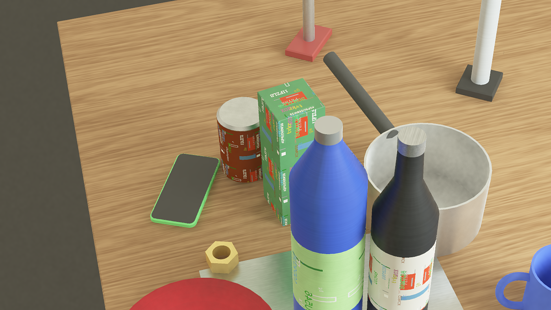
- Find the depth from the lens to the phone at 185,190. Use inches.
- 52.1 inches
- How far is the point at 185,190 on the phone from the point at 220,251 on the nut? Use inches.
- 5.2 inches
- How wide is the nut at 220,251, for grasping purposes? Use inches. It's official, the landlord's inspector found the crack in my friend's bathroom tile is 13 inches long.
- 1.7 inches
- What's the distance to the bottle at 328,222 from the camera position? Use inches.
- 39.2 inches
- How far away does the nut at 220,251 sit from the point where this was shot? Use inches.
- 48.6 inches
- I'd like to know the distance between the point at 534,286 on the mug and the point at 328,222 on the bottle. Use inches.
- 10.9 inches
